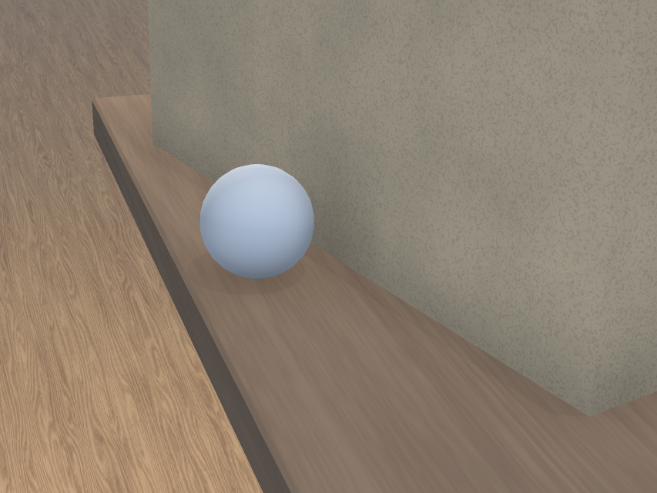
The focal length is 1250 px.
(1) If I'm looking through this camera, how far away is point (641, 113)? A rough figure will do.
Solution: Depth: 46 cm.
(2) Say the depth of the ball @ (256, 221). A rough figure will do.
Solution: About 59 cm from the camera.
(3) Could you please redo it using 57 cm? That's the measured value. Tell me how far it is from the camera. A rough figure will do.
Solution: It's 57 cm away.
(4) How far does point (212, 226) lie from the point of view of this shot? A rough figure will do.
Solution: That's 58 cm.
